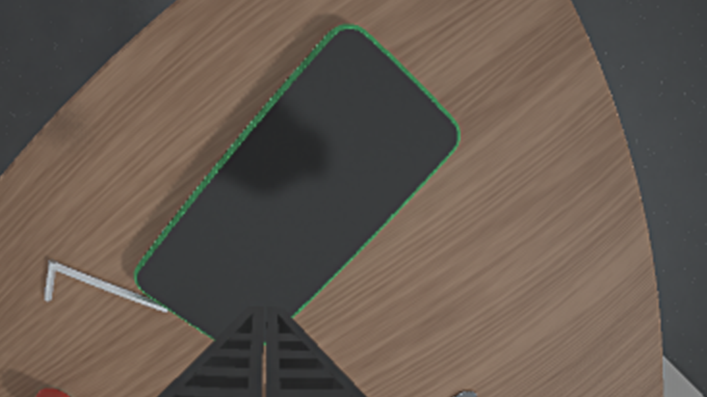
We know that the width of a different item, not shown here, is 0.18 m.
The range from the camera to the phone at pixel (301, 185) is 0.17 m.
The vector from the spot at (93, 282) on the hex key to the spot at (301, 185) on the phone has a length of 0.107 m.
